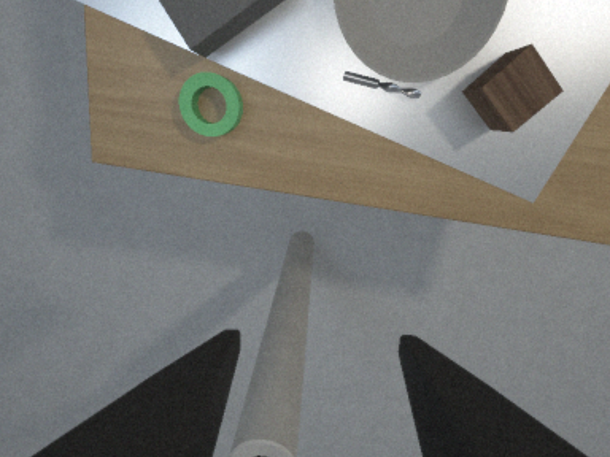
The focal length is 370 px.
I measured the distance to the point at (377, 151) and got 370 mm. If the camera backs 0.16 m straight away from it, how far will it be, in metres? 0.53 m
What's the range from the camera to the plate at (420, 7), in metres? 0.33 m
